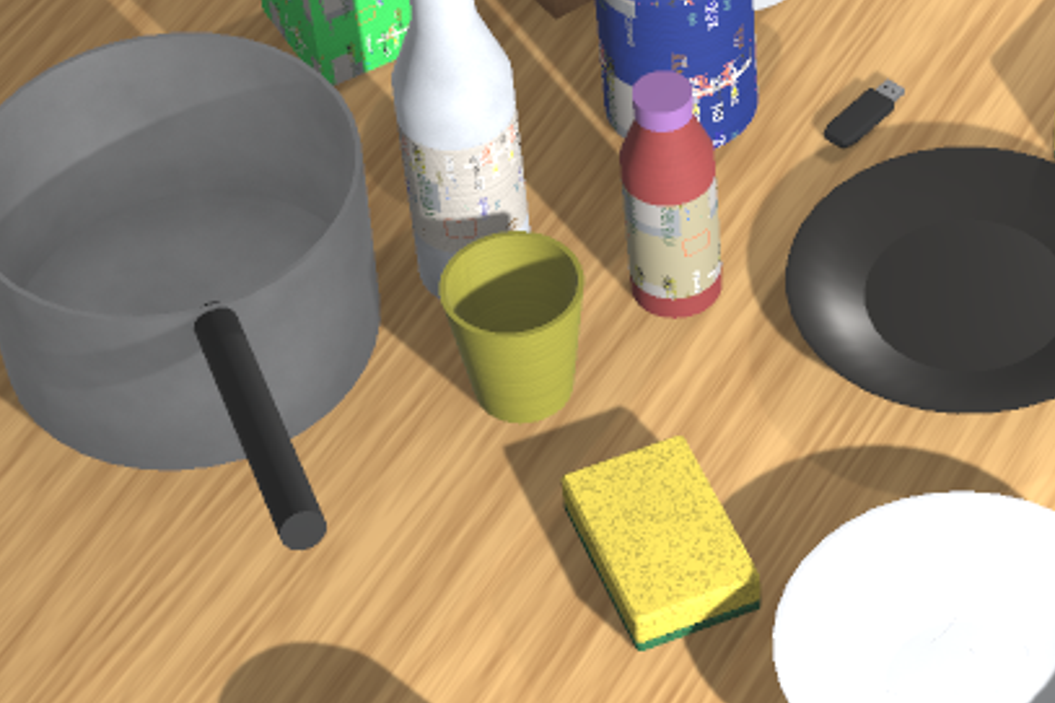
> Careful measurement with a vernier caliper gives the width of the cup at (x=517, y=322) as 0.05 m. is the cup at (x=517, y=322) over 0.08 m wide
Nope
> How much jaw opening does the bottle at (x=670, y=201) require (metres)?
Around 0.04 m
